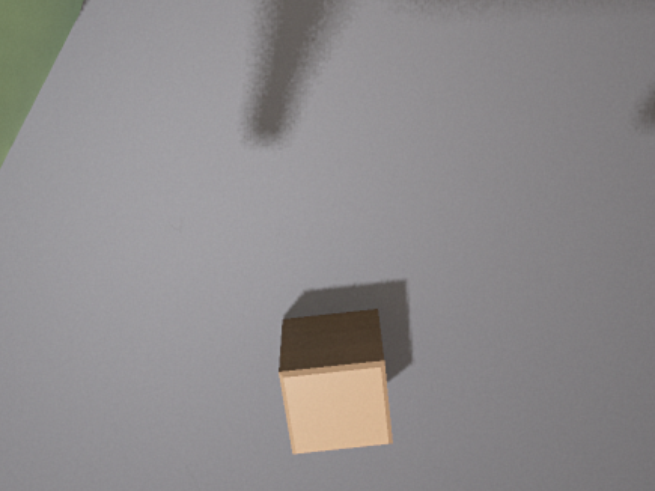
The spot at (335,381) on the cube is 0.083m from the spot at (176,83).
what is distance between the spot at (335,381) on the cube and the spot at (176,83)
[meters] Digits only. 0.083
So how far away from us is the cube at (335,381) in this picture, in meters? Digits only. 0.21
